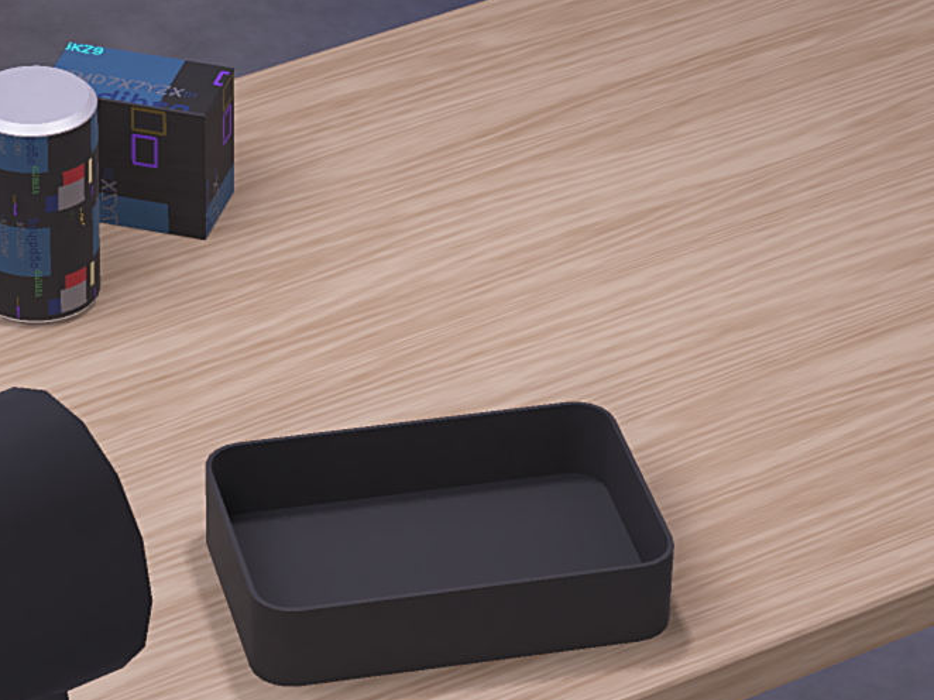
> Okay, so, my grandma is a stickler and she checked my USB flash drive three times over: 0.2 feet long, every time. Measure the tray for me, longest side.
close to 0.7 feet
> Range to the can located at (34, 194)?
The camera is 8.3 feet from the can located at (34, 194).
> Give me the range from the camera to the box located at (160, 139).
Estimated at 8.6 feet.
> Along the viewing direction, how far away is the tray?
Approximately 7.9 feet.
